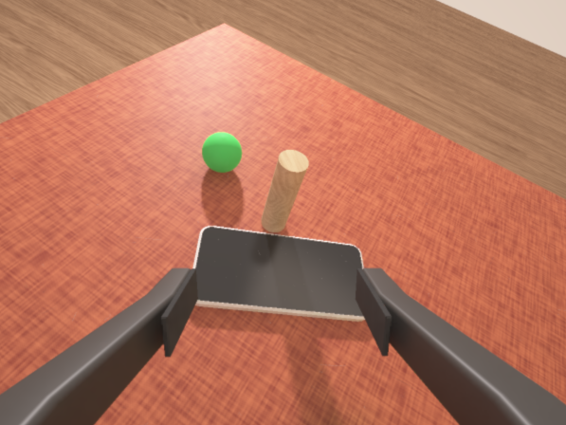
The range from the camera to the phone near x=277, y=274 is 27.6cm.
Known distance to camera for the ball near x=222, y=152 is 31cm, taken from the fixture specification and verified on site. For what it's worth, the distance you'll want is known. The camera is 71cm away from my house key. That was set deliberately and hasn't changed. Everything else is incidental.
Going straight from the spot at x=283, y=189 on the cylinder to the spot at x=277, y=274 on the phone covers 7.1cm.
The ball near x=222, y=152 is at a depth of 31cm.
